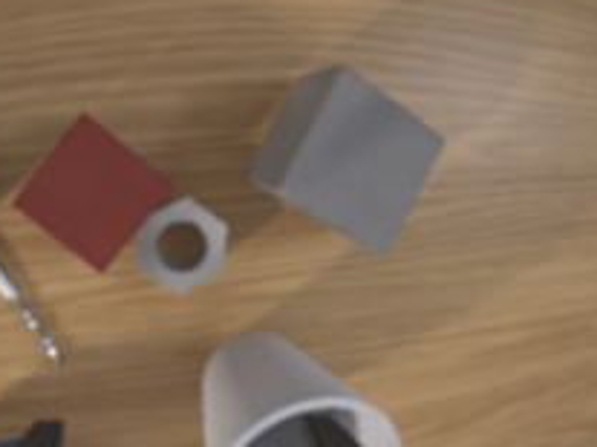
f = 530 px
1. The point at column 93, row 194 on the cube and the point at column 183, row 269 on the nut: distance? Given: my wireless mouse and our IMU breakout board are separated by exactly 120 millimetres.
approx. 53 millimetres
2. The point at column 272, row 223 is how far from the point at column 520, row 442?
approx. 221 millimetres
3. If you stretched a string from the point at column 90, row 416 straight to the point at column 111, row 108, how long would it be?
approx. 134 millimetres
